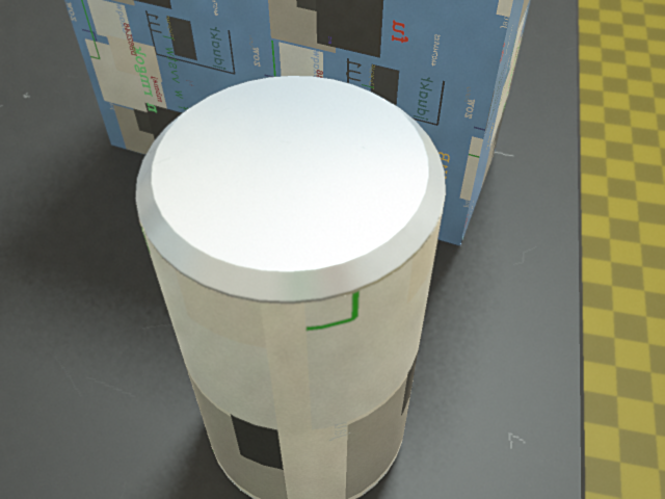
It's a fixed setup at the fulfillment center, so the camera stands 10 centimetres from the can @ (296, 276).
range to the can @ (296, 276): 10 centimetres
